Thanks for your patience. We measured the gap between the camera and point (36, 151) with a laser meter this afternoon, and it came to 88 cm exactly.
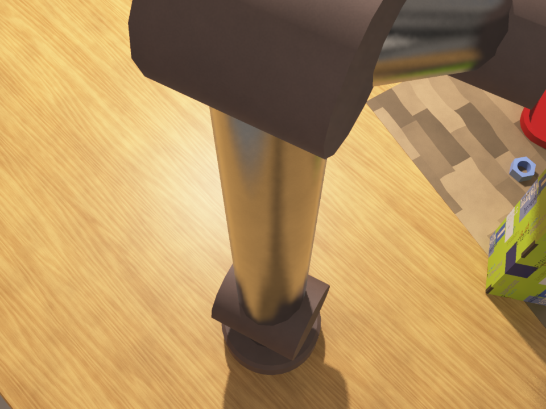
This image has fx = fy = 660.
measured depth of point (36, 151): 88 cm
